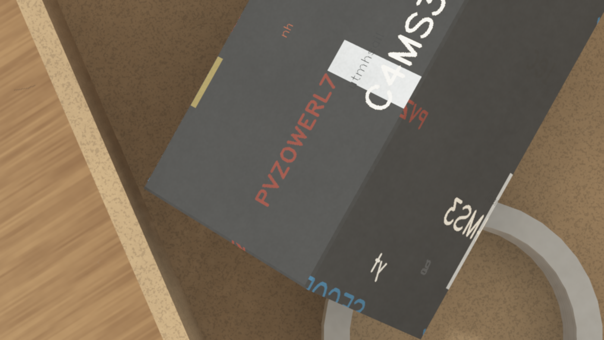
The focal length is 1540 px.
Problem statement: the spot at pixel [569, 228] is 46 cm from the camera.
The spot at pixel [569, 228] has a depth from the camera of 46 cm.
